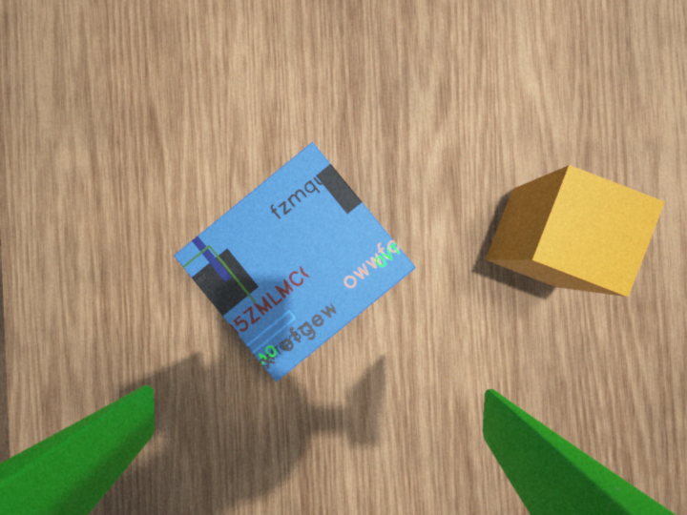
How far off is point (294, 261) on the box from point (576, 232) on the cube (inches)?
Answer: 5.4
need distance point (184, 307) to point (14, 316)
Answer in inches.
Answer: 4.2
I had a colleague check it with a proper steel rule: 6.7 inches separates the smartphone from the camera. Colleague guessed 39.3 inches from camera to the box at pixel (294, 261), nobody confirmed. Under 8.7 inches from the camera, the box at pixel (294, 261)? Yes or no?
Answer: Yes.
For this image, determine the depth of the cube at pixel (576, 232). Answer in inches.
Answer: 5.5
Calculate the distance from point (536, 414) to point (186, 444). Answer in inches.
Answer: 8.5
